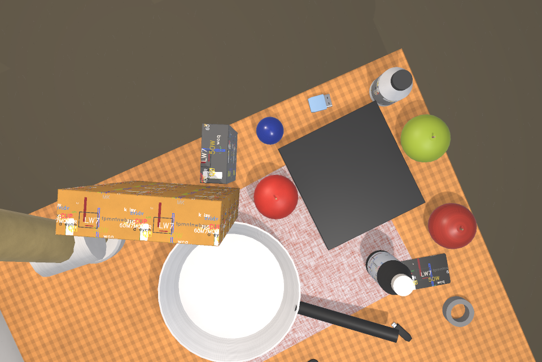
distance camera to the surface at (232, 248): 0.84 meters
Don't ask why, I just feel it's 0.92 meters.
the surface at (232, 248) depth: 0.84 meters
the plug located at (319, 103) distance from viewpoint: 0.83 meters
